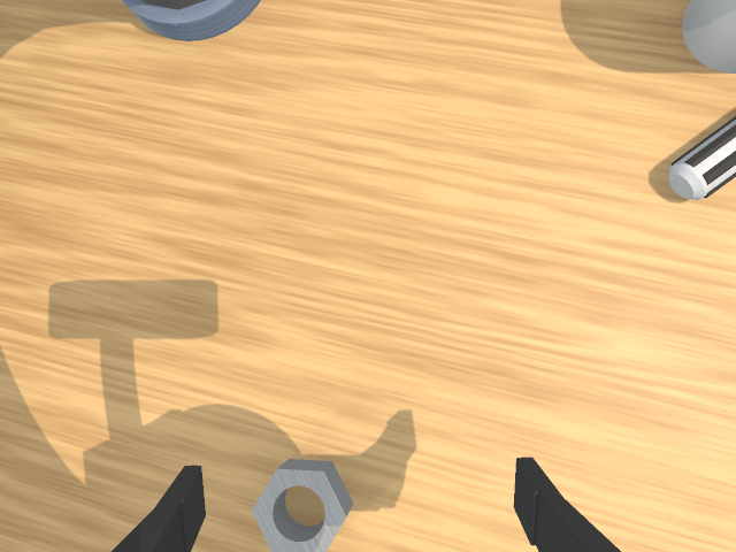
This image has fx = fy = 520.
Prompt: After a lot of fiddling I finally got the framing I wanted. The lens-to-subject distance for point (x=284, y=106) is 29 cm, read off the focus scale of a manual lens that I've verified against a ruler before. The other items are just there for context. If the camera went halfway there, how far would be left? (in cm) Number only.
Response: 14.5

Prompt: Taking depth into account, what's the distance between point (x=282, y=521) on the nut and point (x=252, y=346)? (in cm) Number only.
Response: 8.7

